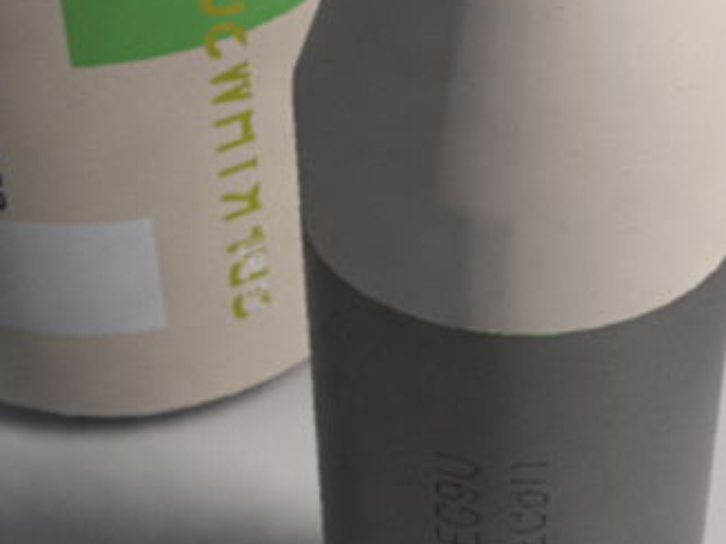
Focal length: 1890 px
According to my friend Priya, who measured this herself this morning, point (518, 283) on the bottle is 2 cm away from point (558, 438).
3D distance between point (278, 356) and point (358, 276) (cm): 11
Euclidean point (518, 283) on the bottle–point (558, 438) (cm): 2
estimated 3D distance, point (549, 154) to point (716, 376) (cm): 4
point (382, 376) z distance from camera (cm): 19
